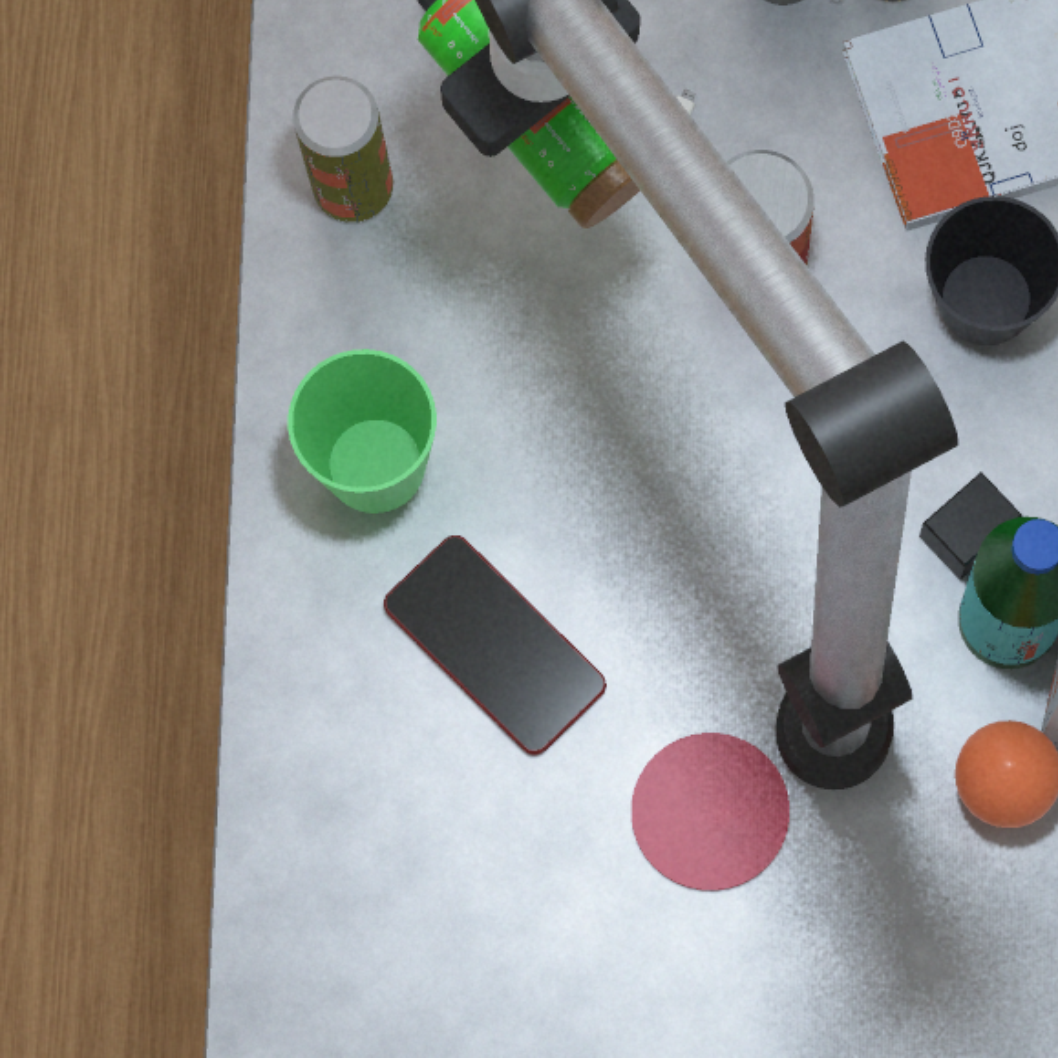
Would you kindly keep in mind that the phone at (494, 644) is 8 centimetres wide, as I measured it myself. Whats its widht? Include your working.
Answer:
Actual span ≈ 8.0 cm, as given
There's nothing to calculate: the width is 8.0 cm.
